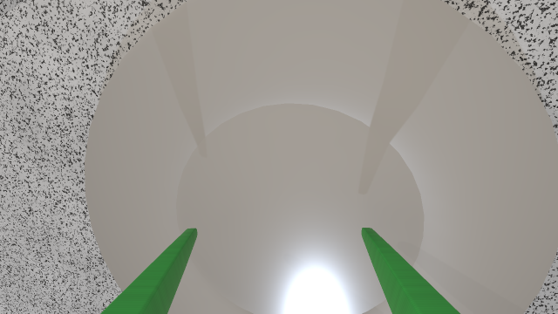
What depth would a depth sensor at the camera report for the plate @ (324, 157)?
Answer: 5 in
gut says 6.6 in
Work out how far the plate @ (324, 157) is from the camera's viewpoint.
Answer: 5 in
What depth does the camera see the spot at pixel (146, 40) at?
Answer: 4.5 in
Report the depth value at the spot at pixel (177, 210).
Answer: 5.9 in
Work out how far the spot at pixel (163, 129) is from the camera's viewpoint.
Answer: 5.1 in
